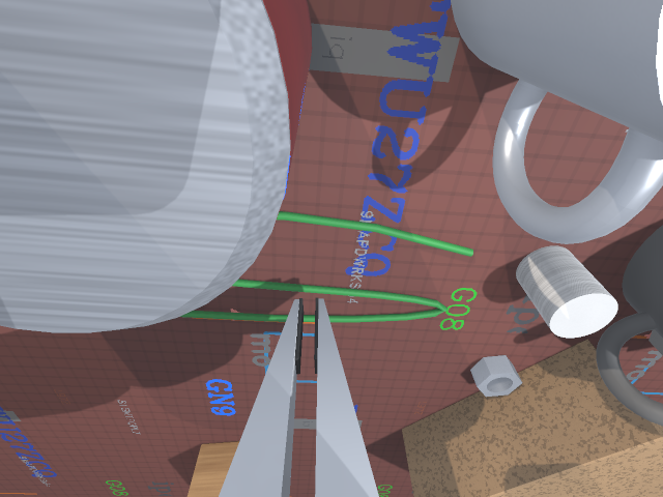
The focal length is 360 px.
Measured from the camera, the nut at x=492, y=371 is 9.1 inches away.
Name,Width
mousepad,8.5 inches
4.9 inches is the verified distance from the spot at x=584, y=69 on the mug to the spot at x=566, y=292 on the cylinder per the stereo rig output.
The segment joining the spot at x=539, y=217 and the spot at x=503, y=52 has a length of 1.9 inches.
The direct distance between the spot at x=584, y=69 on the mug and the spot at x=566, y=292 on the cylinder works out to 4.9 inches.
